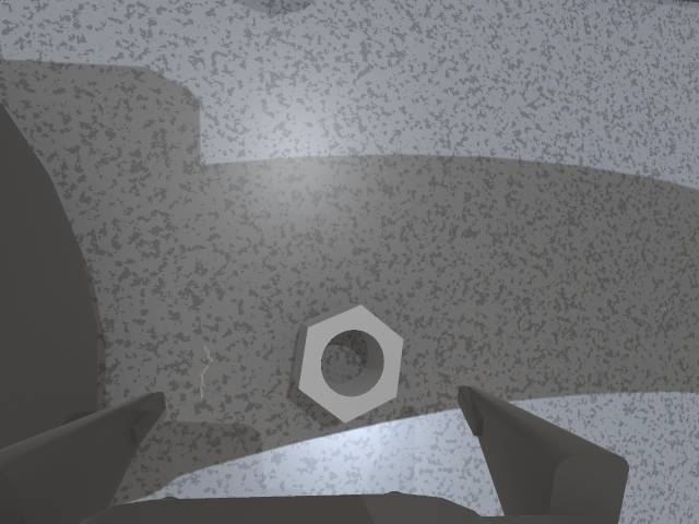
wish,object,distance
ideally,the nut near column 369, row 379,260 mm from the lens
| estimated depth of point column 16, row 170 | 101 mm |
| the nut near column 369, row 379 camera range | 127 mm |
